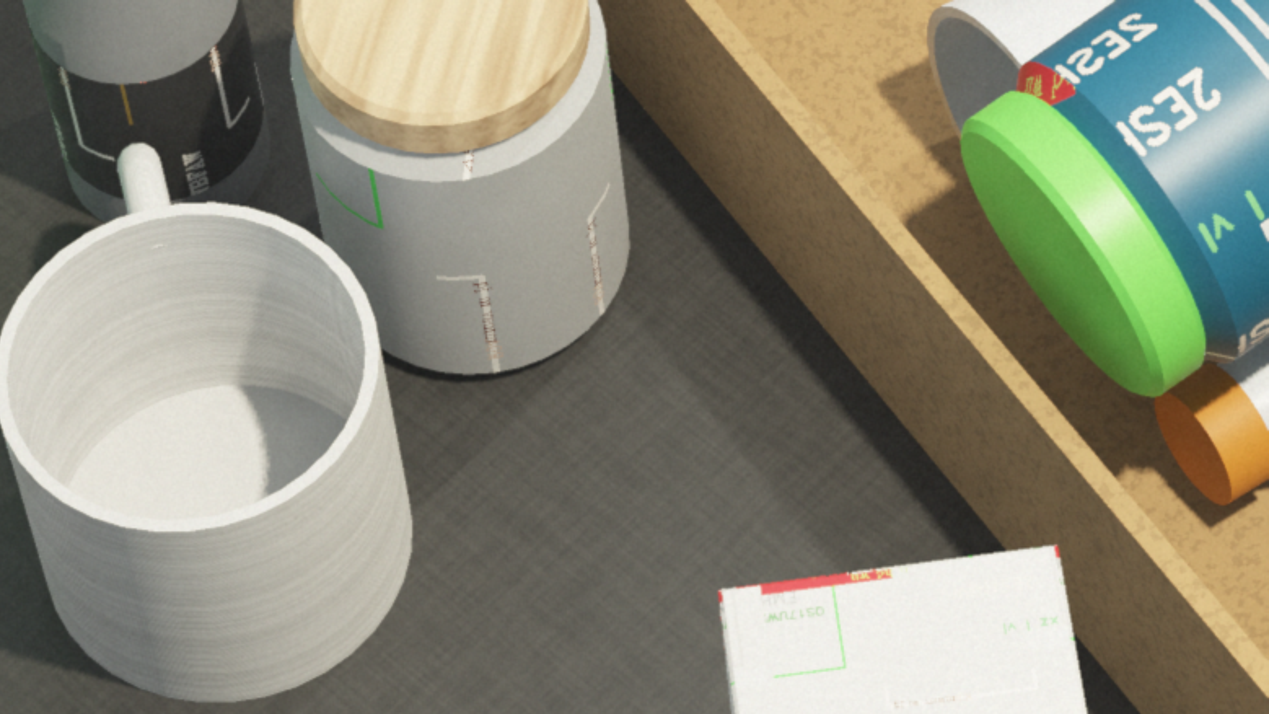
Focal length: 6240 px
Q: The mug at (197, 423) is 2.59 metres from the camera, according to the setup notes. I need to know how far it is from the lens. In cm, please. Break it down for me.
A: Distance from the camera ≈ 259.0 cm (from the question)
Answer: 259.0 cm
